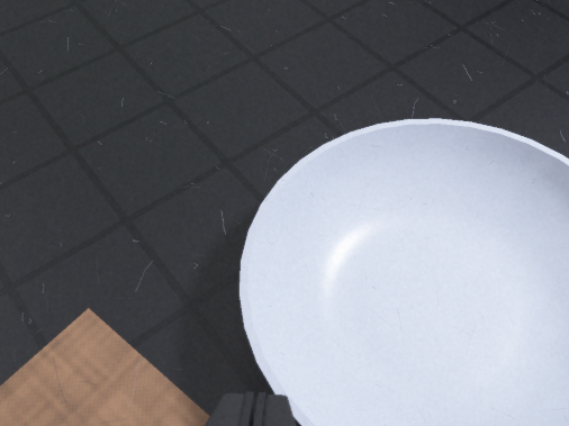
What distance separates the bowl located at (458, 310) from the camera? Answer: 22.4 cm
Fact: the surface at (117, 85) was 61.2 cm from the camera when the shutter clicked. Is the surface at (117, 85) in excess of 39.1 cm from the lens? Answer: Yes
